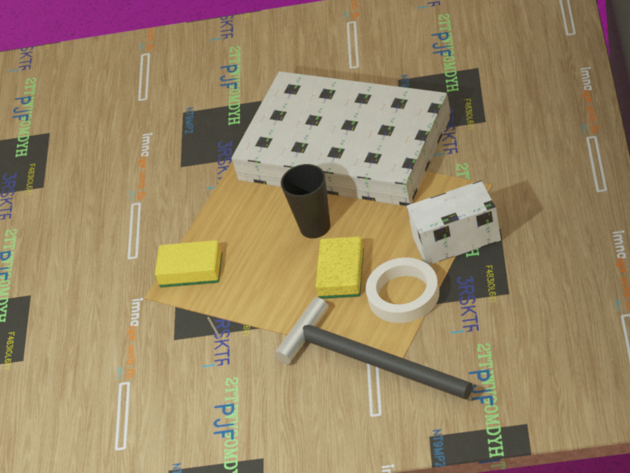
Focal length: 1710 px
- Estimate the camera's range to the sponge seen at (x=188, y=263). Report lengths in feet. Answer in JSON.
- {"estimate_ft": 8.6}
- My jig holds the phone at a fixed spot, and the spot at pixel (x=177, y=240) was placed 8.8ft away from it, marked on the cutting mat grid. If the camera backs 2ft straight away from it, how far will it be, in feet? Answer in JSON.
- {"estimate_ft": 10.8}
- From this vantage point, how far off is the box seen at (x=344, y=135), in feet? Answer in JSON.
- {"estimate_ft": 8.8}
